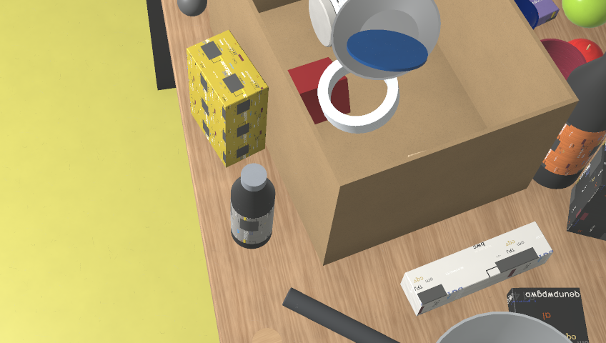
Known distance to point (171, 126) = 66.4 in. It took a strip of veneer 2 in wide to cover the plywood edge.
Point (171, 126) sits 66.4 in from the camera.
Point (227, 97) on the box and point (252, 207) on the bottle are 4 in apart.
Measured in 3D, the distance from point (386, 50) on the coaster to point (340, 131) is 5.2 in.
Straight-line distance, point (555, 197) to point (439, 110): 5.7 in.
